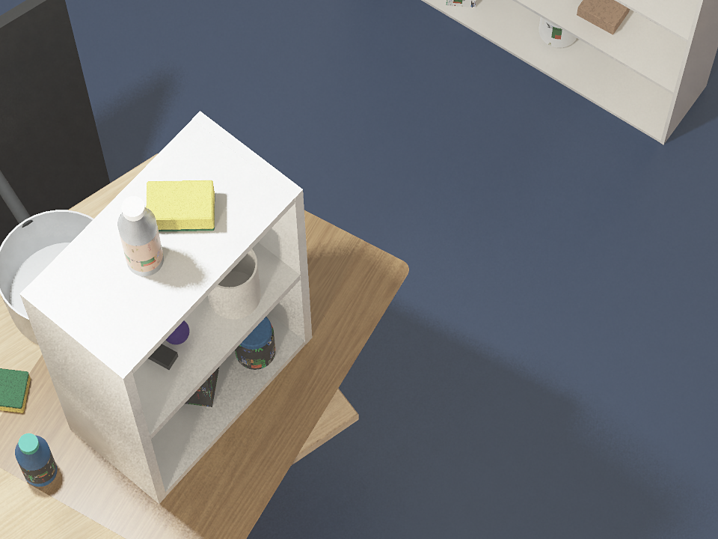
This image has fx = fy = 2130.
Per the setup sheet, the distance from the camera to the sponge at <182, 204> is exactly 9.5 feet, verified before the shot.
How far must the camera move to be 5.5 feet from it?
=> 4 feet
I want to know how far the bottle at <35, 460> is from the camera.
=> 10.7 feet
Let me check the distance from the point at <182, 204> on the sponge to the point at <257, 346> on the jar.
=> 1.6 feet
